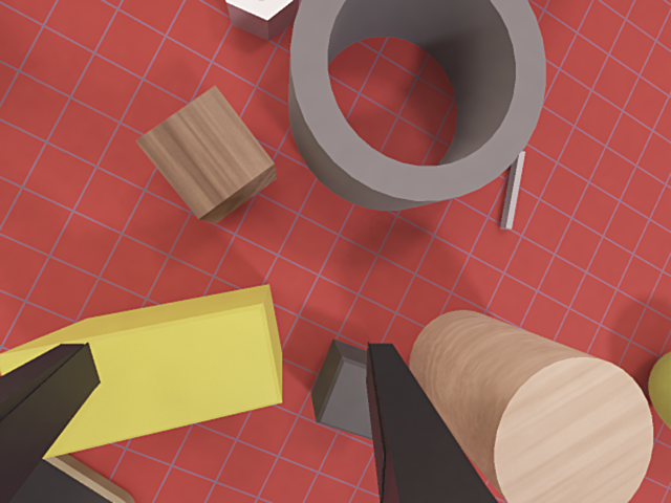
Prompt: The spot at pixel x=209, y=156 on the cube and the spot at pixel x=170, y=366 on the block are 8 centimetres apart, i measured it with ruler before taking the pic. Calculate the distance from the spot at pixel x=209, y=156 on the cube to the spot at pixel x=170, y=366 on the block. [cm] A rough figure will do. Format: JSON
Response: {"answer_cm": 8}

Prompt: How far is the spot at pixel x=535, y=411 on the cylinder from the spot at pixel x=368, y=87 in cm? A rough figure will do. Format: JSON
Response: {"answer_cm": 16}

